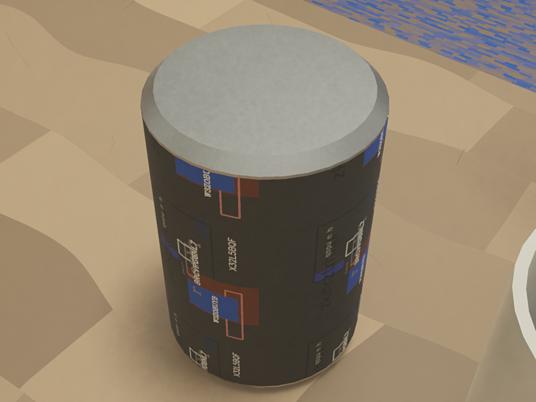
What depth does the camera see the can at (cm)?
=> Approx. 20 cm.
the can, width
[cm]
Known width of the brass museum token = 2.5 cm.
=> Approx. 7 cm.
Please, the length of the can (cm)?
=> Approx. 12.5 cm.
